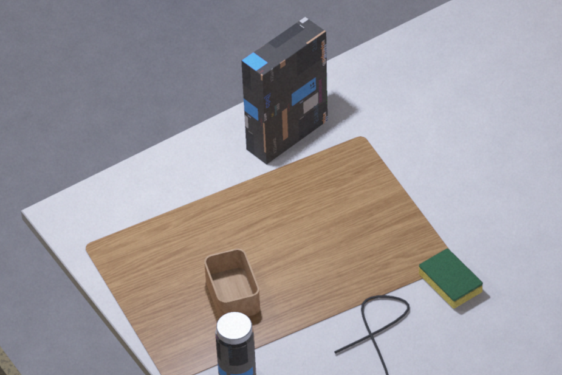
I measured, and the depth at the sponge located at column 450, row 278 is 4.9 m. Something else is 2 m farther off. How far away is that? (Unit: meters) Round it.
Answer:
6.9 m
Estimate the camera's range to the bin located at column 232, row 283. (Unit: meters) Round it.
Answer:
4.9 m
